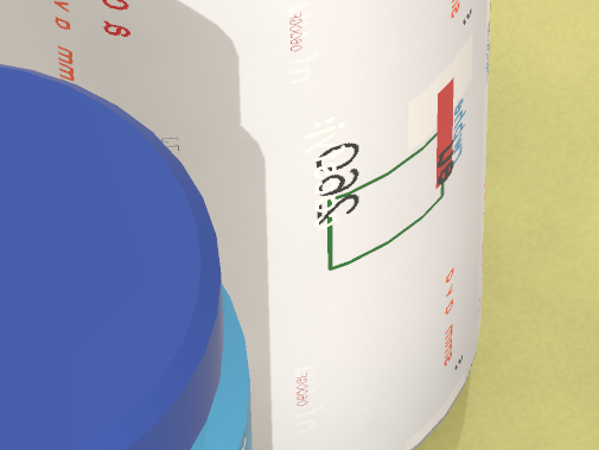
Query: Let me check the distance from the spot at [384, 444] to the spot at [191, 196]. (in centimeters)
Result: ~12.6 centimetres
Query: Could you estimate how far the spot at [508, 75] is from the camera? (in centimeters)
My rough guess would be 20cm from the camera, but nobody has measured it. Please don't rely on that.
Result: ~68 centimetres
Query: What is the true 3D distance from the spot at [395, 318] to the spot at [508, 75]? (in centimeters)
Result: ~8 centimetres
